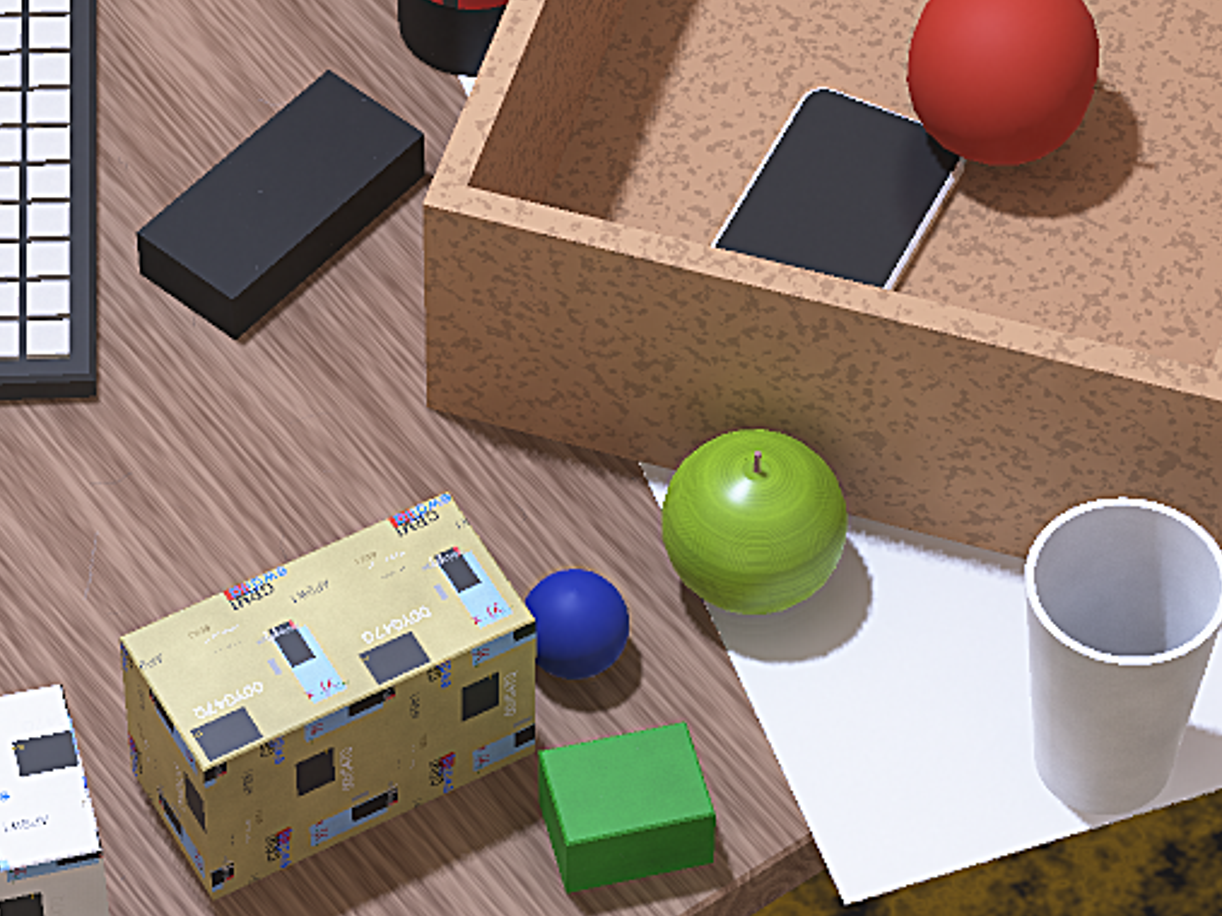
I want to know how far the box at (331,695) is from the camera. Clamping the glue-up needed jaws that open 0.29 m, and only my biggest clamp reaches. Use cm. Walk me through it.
Real span ≈ 15.2 cm
Edges: (141, 780), (524, 604)
Apparent span = √((524 - 141)² + (780 - 604)²) = 422 px
Focal length ≈ 5850 px
Depth = focal length · real span / apparent span = 5850 · 15.2 / 422 = 210.7 cm
